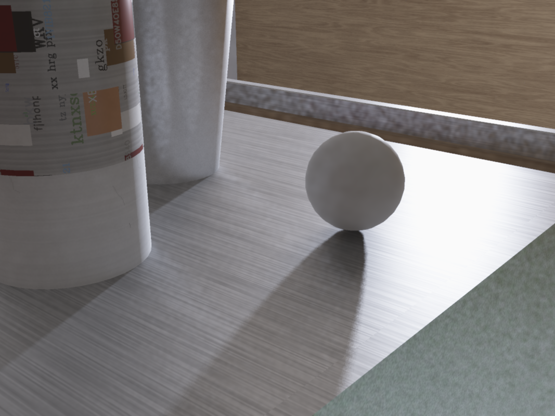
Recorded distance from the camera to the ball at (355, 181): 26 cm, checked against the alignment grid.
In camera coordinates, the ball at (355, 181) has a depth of 26 cm.
